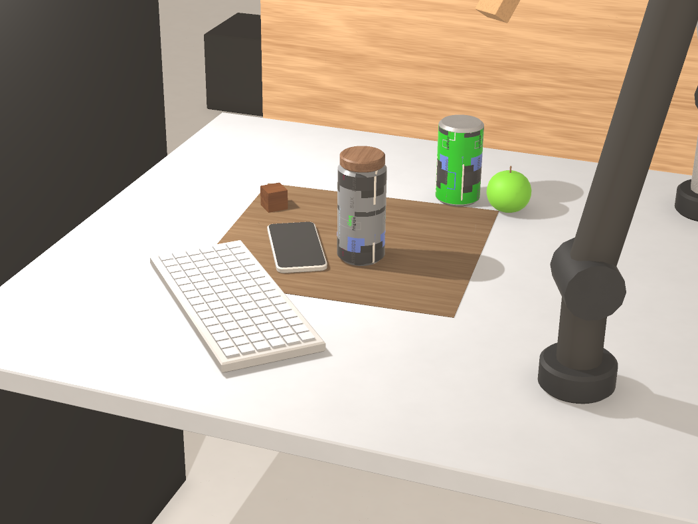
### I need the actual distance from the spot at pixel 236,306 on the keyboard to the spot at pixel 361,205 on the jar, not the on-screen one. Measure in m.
0.22

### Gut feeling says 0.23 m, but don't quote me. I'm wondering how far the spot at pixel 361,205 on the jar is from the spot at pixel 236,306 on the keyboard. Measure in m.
0.22

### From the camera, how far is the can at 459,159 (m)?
1.87

